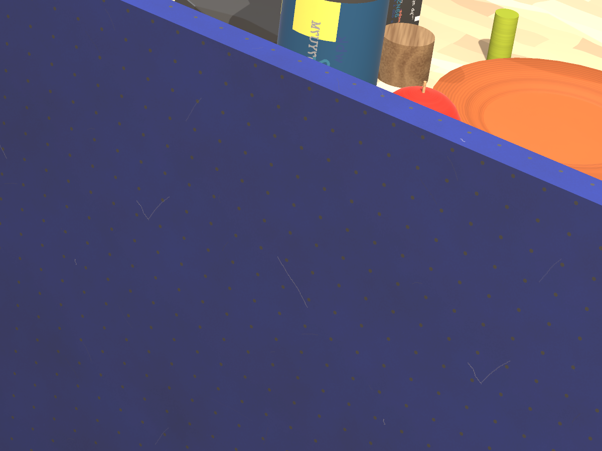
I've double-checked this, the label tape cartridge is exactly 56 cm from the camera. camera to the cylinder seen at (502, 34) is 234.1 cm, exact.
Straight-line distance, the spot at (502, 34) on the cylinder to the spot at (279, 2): 28.6 cm.
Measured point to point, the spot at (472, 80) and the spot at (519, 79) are 6.6 cm apart.
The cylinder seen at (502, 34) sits 234.1 cm from the camera.
